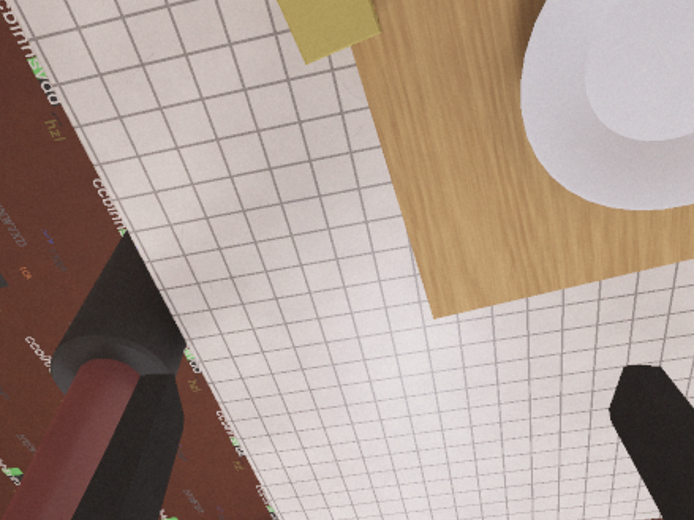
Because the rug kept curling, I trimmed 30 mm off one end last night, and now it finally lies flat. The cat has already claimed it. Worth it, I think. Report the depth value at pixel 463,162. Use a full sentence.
In camera coordinates, pixel 463,162 has a depth of 323 mm.
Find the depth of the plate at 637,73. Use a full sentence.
The range from the camera to the plate at 637,73 is 289 mm.
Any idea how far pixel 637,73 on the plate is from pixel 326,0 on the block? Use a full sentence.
The straight-line distance between pixel 637,73 on the plate and pixel 326,0 on the block is 174 mm.
